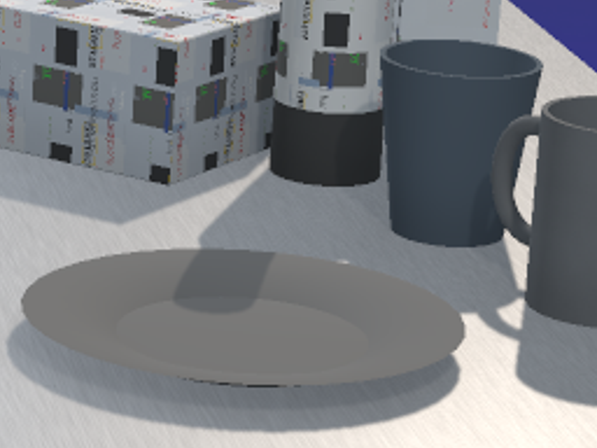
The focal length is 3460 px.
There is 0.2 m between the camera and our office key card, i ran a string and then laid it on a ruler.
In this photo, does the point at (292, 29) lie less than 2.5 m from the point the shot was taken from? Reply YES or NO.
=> YES
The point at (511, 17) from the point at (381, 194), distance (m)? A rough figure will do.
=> Roughly 0.5 m
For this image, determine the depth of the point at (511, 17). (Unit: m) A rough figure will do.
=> Roughly 2.3 m
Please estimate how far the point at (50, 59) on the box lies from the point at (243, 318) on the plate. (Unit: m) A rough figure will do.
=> Roughly 0.3 m
